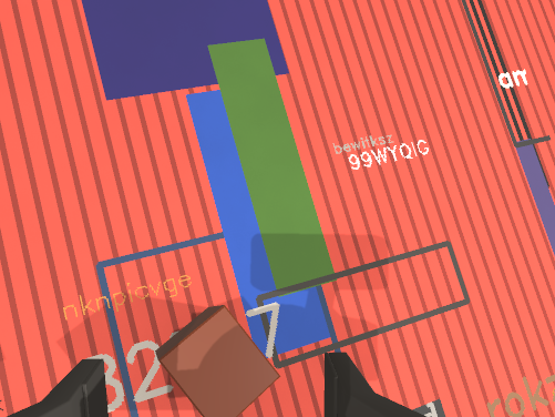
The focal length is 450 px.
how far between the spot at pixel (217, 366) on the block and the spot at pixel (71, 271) I'd say 10 centimeters.
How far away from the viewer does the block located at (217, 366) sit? That's 18.9 centimeters.
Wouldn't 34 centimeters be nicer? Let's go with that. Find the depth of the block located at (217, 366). Roughly 18.9 centimeters.
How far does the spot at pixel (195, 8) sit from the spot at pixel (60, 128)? Just about 11.5 centimeters.
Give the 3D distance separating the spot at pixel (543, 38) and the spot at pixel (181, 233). Around 32.2 centimeters.
